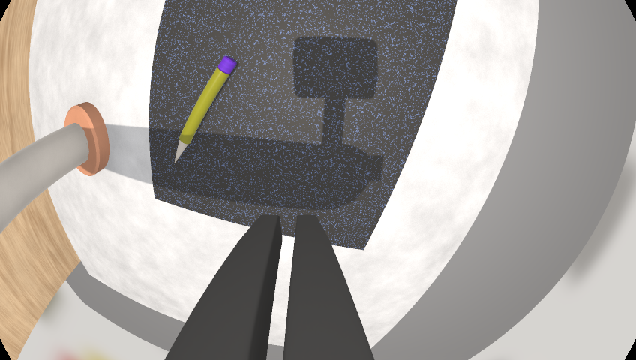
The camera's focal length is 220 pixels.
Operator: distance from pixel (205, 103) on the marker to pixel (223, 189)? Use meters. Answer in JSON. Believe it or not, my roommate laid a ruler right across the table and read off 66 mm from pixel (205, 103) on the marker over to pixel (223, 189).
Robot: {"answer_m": 0.066}
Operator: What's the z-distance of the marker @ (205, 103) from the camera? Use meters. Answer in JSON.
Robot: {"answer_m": 0.119}
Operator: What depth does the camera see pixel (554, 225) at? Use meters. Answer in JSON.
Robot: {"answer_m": 0.929}
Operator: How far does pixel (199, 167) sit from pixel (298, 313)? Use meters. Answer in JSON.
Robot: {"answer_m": 0.141}
